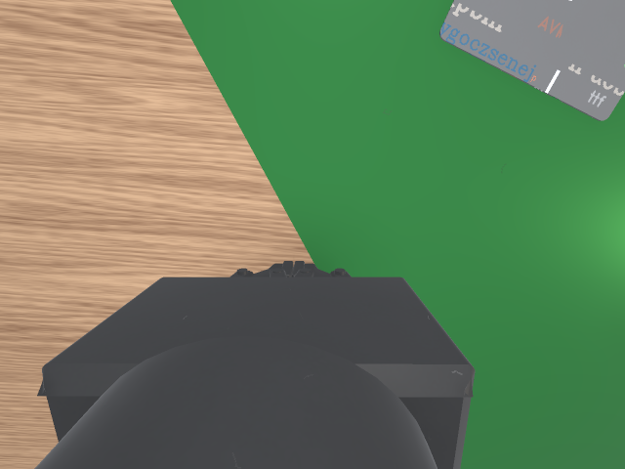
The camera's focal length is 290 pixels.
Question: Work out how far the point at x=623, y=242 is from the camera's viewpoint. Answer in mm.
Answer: ~144mm

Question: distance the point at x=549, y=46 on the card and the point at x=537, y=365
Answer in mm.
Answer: ~159mm

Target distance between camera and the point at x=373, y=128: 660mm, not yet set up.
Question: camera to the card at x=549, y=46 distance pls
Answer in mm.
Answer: ~121mm

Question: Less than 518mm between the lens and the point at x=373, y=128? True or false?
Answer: true

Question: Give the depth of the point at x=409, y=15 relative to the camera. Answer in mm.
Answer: ~118mm

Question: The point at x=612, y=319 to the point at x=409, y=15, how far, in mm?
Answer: ~185mm

